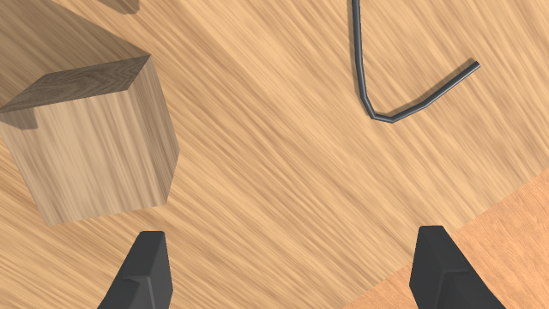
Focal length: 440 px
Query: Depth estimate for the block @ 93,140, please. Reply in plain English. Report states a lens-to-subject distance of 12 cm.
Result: Depth: 12 cm.
